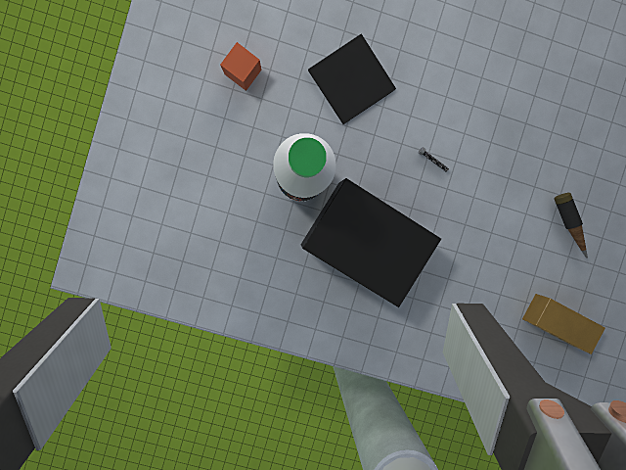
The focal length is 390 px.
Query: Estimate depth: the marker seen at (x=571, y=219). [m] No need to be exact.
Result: 0.48 m or so.
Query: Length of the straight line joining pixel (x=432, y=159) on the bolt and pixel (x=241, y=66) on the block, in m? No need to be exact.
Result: Looks like 0.25 m.
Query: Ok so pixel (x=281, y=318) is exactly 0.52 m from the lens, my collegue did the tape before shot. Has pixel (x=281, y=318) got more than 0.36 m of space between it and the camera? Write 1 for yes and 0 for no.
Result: 1
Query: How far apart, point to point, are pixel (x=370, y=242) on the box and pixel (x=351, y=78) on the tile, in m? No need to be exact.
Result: Straight line: 0.22 m.
